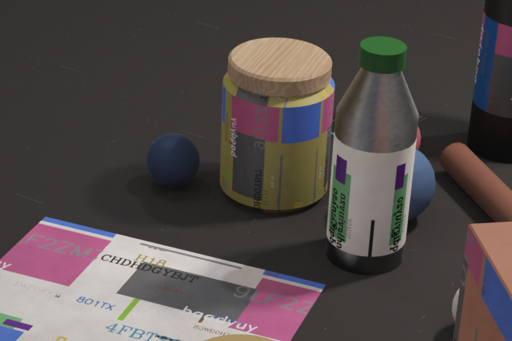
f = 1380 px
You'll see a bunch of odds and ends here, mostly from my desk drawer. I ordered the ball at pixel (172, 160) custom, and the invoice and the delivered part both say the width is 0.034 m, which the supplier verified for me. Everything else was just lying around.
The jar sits 0.831 m from the camera.
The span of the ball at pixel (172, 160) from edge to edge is 0.034 m.
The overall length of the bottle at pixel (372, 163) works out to 0.141 m.
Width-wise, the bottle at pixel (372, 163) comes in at 0.047 m.
